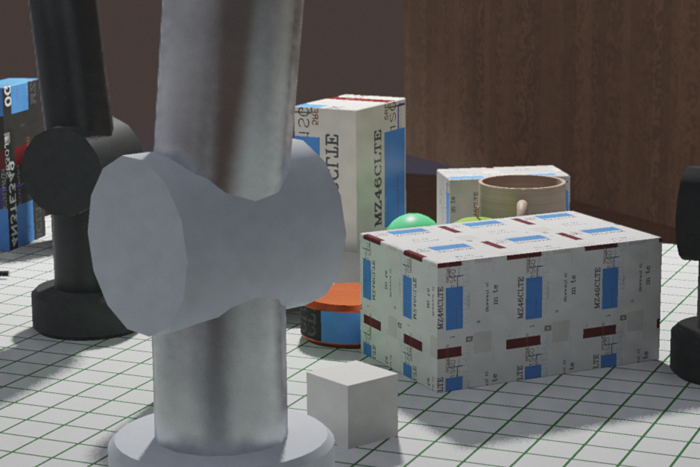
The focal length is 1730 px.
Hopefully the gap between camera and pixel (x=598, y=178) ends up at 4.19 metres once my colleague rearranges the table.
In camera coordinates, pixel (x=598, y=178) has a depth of 5.592 metres.
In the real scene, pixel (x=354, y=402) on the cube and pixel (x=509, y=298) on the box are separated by 0.185 metres, point to point.
